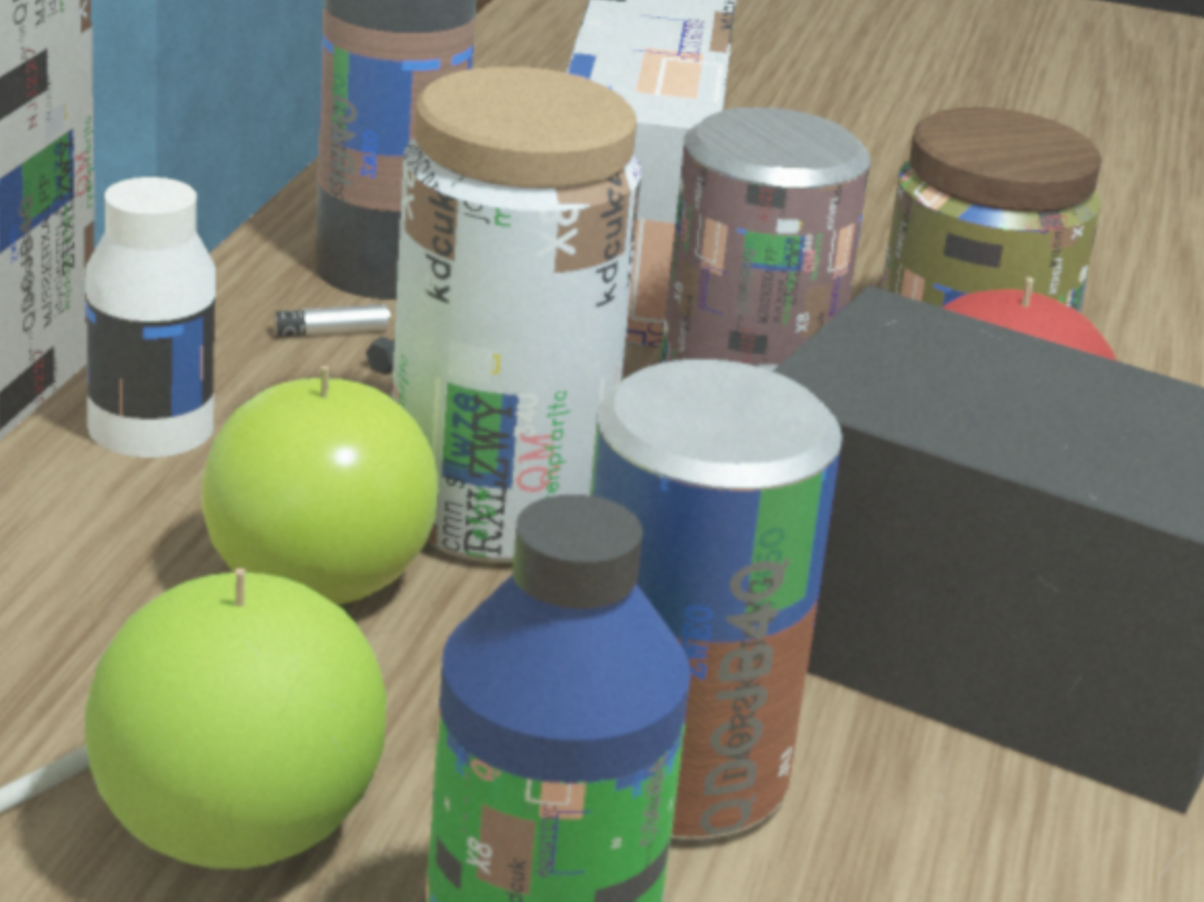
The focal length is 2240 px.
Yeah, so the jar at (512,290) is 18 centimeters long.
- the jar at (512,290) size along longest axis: 18 centimeters.
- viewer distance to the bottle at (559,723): 57.7 centimeters.
